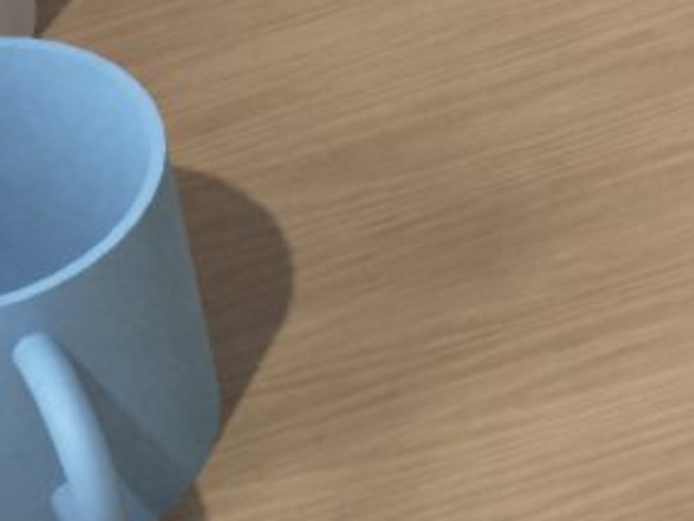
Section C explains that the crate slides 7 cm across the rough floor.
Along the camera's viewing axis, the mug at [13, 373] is 75 cm out.
